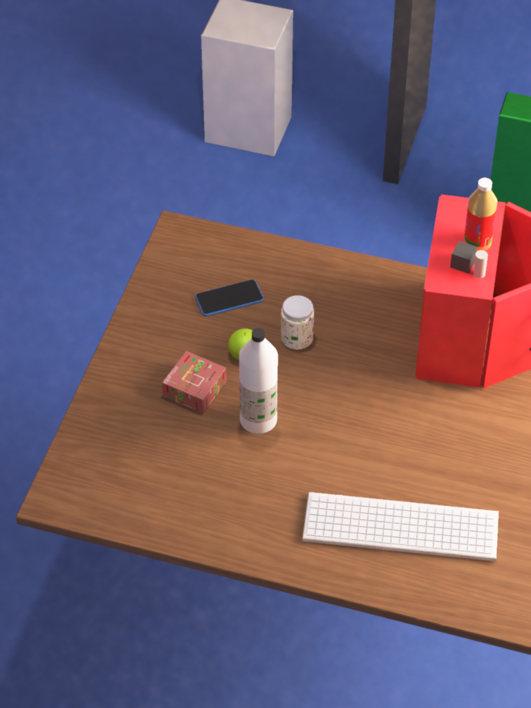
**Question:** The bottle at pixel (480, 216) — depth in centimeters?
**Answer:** 412

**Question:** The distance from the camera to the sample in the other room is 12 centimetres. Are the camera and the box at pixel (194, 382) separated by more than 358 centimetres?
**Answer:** yes

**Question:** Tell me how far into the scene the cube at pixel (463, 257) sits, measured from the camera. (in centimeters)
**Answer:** 413

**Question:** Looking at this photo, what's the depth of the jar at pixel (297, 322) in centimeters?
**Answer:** 435

